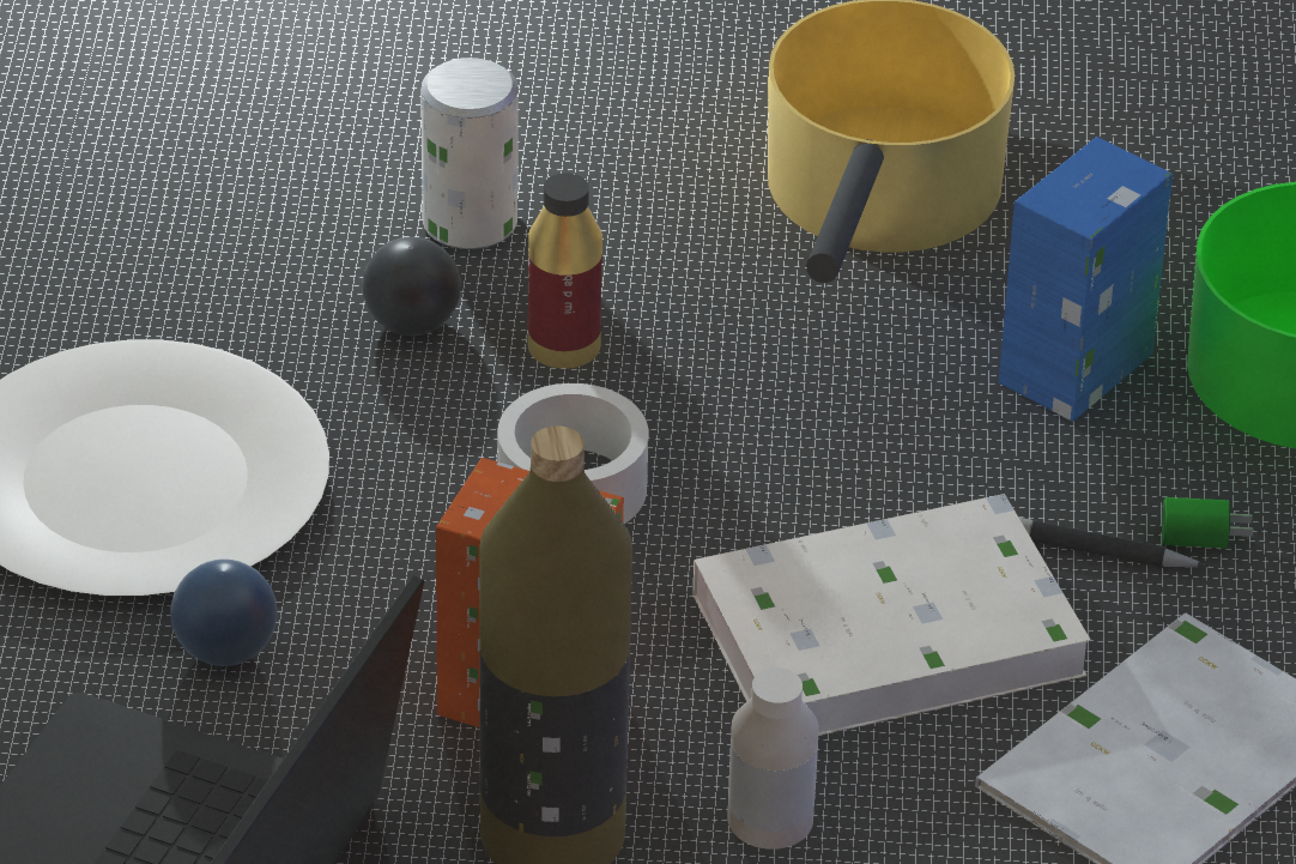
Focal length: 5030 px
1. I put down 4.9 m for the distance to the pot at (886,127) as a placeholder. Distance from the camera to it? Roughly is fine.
3.6 m
